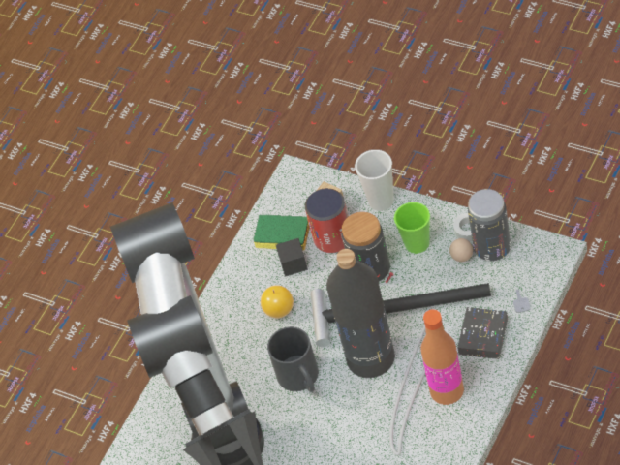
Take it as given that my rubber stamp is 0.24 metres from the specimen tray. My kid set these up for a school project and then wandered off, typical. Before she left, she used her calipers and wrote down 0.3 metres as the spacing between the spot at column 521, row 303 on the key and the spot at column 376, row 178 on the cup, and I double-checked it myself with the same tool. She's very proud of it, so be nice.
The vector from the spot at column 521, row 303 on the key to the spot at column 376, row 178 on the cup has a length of 0.3 metres.
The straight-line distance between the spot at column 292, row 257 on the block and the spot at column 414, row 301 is 0.21 metres.
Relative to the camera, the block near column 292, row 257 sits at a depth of 3.13 metres.
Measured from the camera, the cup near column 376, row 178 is 3.13 metres away.
